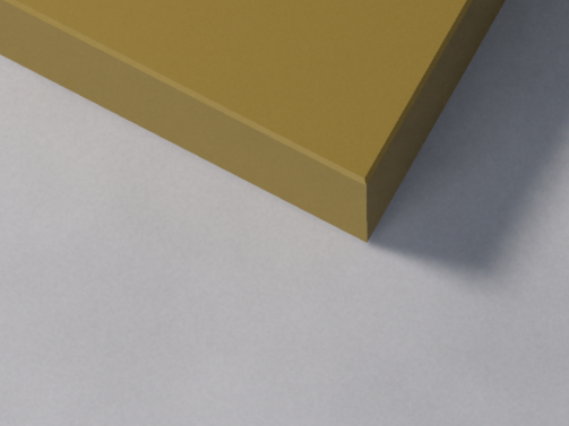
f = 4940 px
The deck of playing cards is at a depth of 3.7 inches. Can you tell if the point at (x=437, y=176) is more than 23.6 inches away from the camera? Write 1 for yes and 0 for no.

1

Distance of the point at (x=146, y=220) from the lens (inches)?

34.5 inches.

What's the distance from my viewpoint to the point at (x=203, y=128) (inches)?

34 inches.

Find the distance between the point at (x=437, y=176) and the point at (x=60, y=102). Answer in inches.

2.7 inches.

